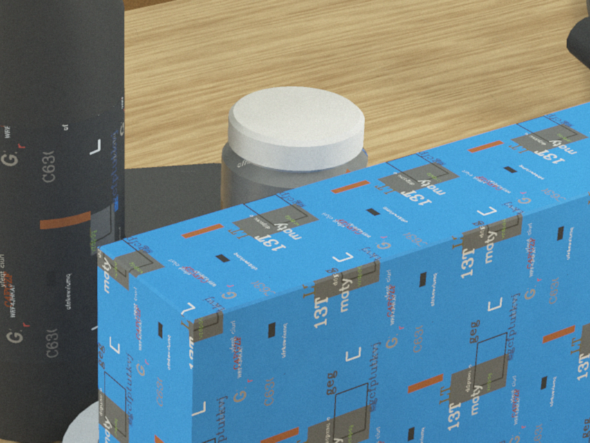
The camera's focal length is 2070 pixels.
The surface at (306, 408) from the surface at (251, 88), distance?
586mm
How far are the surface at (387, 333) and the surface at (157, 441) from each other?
82mm
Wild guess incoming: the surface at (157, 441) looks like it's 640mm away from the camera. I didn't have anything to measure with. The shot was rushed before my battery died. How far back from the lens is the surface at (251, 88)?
1228mm
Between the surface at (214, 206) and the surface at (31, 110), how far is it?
267mm
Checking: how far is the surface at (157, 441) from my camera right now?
653mm
